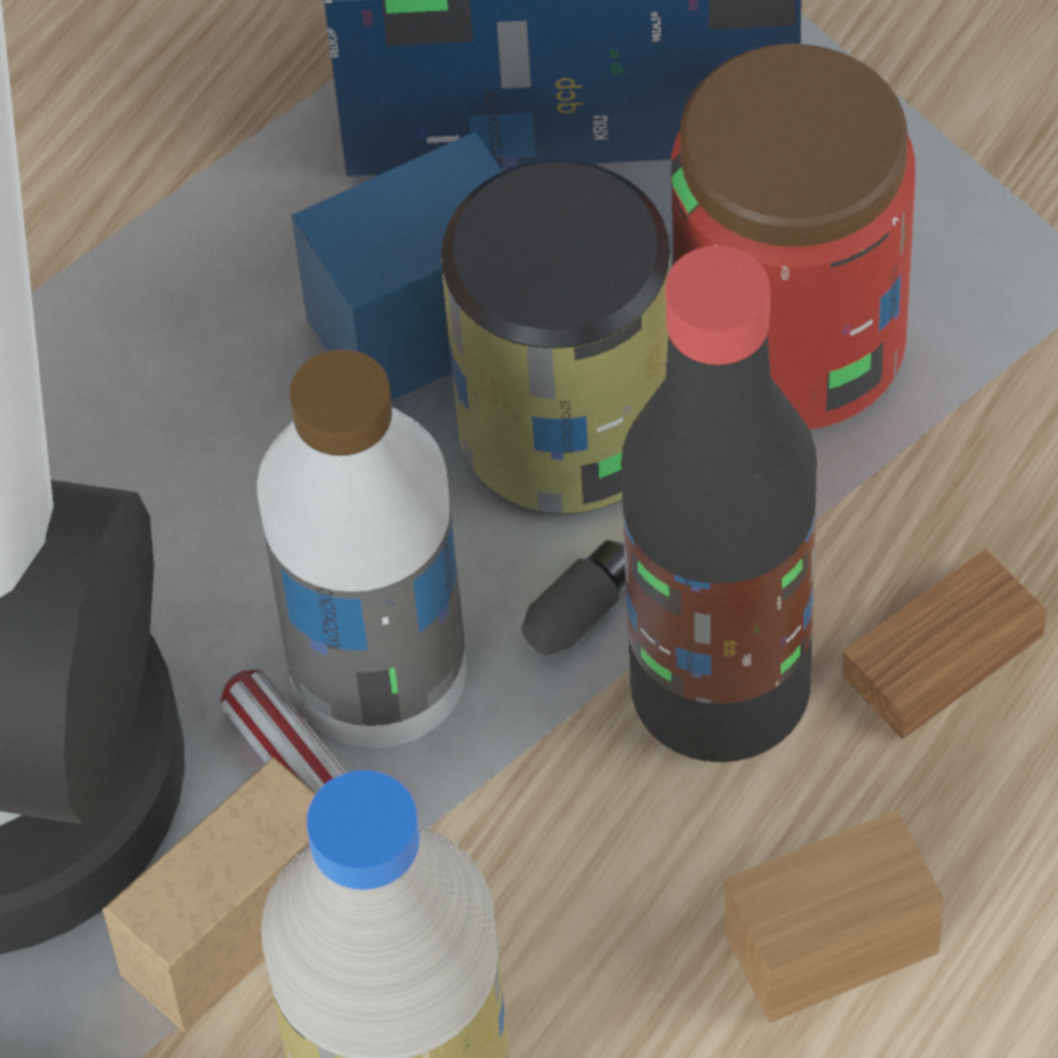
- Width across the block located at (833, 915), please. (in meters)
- About 0.07m.
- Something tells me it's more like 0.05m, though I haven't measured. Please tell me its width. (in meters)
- That'd be about 0.07m.
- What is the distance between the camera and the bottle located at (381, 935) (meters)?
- The camera is 1.23m from the bottle located at (381, 935).
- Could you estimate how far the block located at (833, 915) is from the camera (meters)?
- 1.38m, roughly.
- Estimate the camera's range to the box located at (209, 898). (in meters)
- 1.37m from the camera.
